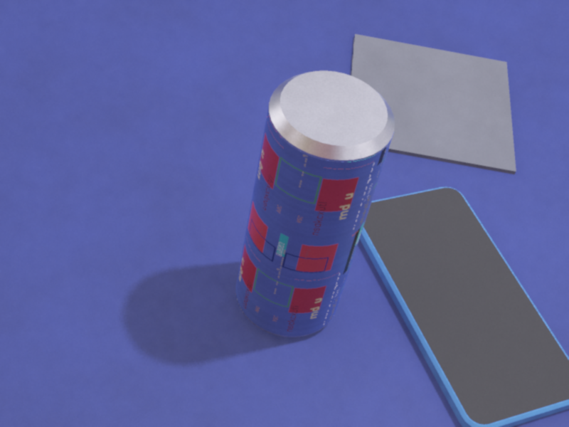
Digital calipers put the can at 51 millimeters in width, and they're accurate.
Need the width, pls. 51 millimeters
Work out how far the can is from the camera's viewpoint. About 393 millimeters
